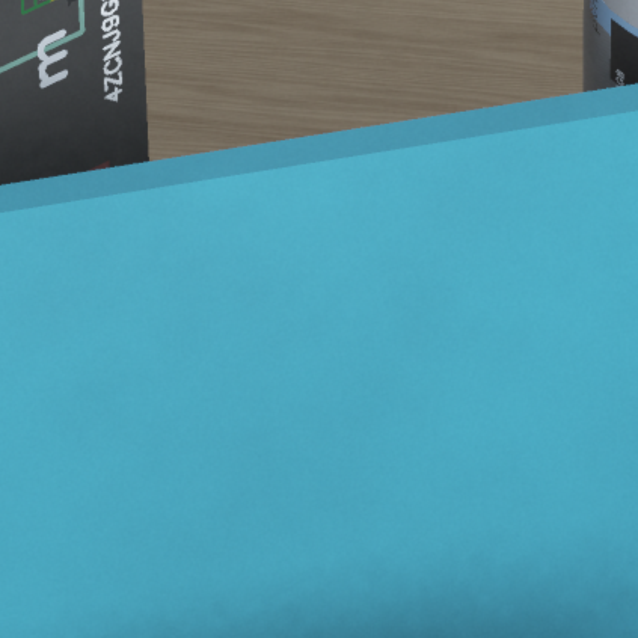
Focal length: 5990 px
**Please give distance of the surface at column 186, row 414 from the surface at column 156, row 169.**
approx. 0.06 m

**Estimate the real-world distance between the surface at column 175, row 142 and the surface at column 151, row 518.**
approx. 1.51 m

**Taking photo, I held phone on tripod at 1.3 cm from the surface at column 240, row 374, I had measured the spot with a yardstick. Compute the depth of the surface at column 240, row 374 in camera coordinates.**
About 1.28 m, going by the photo. Is 1.3 cm a typo?

